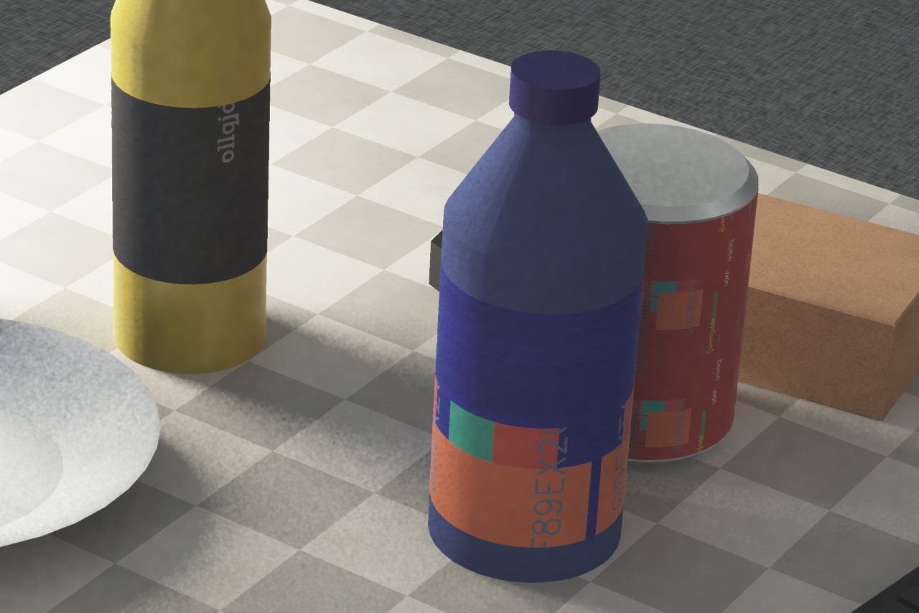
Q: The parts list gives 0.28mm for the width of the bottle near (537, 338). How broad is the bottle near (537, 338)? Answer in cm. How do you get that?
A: 0.28mm can't be right, so I'll go by the picture.
Distance from the camera ≈ 107.3 cm
Opposite edges: (438, 310), (639, 322)
Size in pixels = √((639 - 438)² + (322 - 310)²) = 201 px
Focal length ≈ 3130 px
Physical size = distance from the camera × size in pixels / focal length = 107.3 × 201 / 3130 = 6.9 cm
